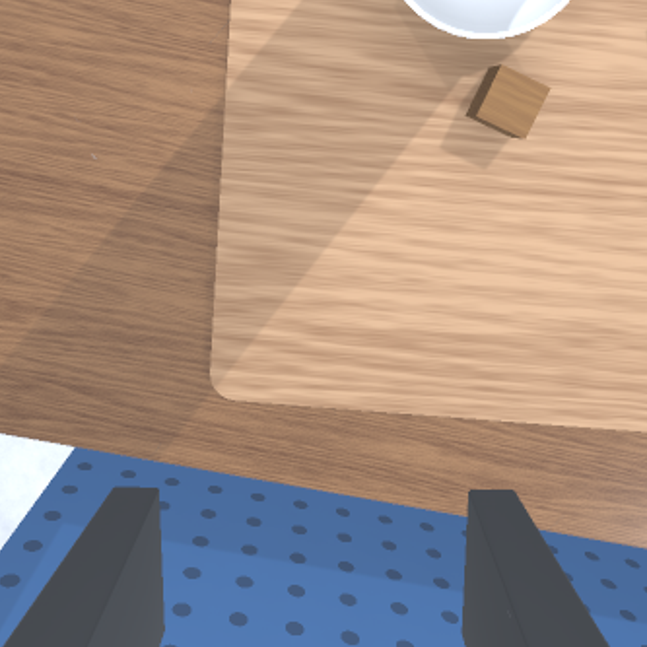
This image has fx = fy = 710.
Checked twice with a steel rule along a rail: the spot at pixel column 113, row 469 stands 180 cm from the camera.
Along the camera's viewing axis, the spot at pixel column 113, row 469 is 180 cm out.
